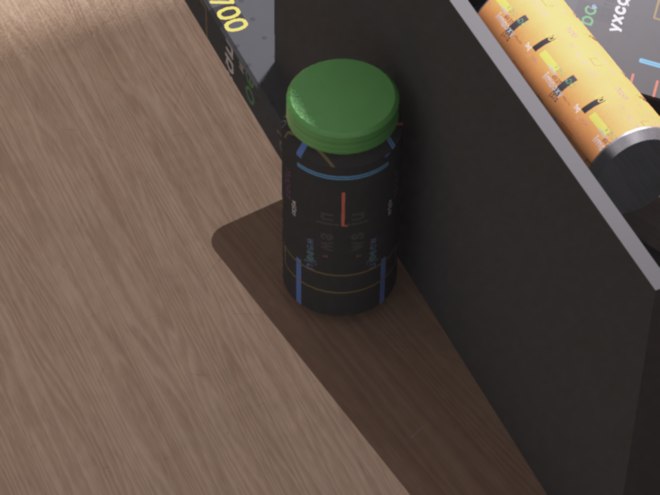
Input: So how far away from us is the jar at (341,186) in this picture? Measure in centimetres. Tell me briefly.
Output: Depth: 126cm.
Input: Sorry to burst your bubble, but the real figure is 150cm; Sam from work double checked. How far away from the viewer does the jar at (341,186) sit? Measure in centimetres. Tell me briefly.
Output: The answer is 150cm.
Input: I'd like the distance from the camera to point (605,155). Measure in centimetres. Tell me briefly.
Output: It's 145.1cm away.
